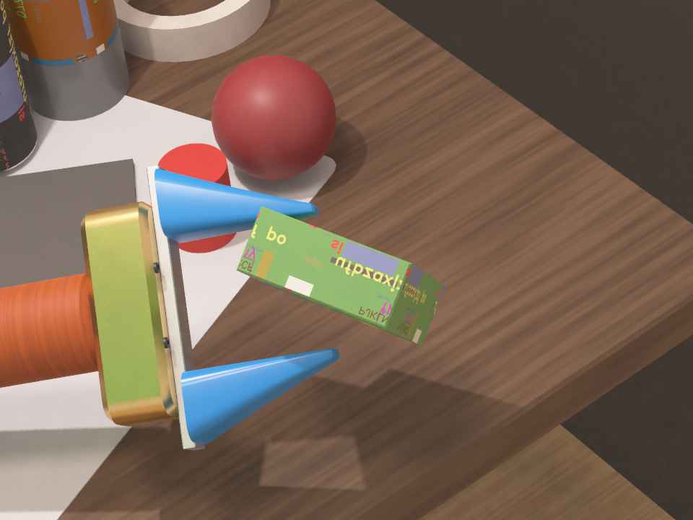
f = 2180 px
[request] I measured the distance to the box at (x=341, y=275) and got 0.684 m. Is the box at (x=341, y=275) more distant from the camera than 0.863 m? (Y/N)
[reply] N
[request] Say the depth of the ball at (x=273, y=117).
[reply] 0.837 m
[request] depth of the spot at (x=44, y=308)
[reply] 0.721 m
